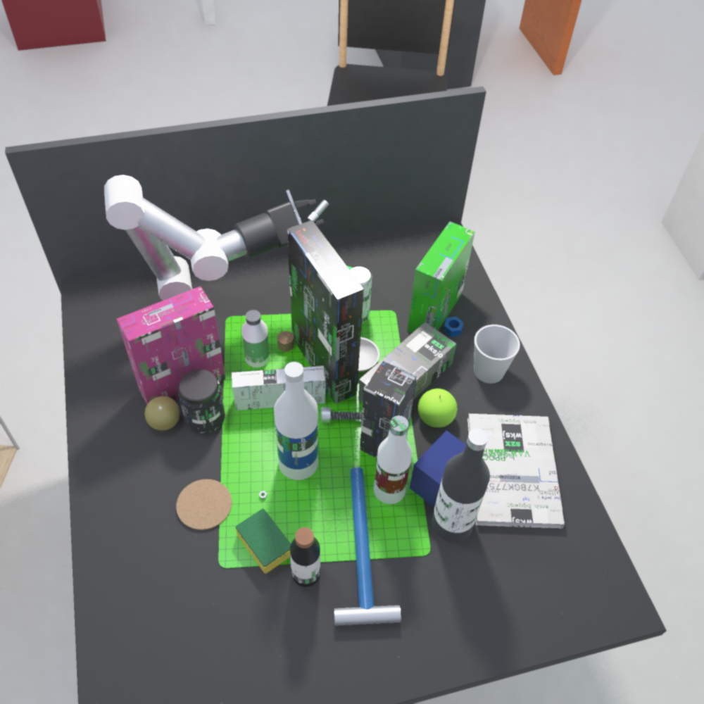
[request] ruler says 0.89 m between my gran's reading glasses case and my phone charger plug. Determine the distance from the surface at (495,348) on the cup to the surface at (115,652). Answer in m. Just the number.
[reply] 0.93
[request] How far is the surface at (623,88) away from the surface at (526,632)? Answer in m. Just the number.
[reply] 3.21
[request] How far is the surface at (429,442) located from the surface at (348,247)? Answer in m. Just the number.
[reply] 0.57
